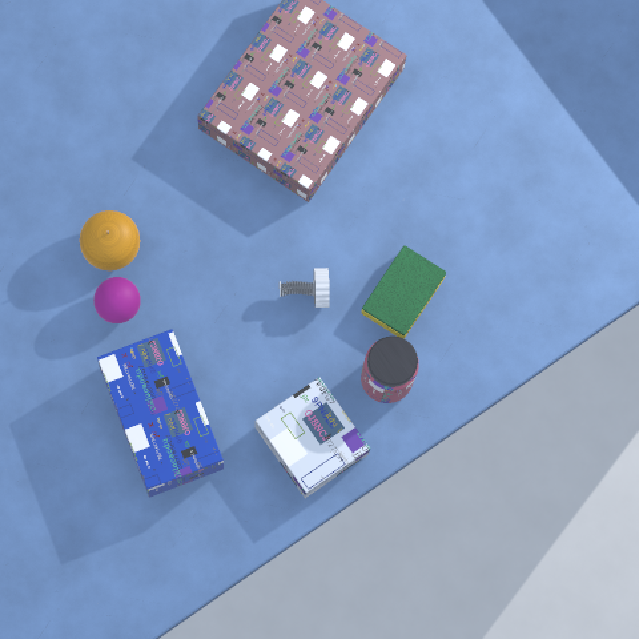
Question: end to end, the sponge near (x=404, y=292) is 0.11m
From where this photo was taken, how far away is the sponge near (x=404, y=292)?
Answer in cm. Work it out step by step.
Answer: Real size ~ 11.0 cm (your figure)
Edge pixels: (381, 325), (425, 258)
Size in pixels = sqrt((425 - 381)**2 + (325 - 258)**2) = 80 px
Focal length ~ 2340 px
Depth = focal length * real size / size in pixels = 2340 * 11.0 / 80 = 321.8 cm
